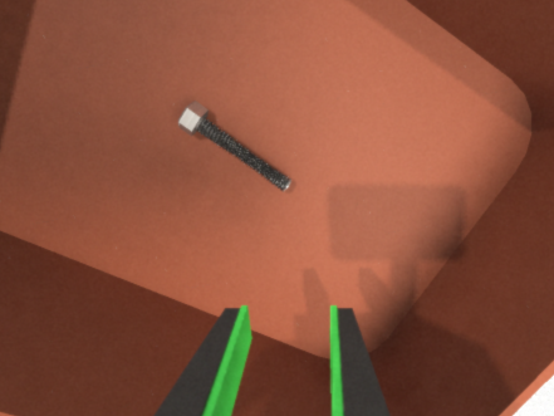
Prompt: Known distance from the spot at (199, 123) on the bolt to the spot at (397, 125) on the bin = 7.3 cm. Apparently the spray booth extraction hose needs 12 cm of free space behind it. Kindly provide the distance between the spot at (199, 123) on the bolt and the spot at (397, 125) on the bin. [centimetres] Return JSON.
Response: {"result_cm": 7.3}

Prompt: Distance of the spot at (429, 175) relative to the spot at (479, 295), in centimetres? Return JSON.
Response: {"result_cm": 5.1}

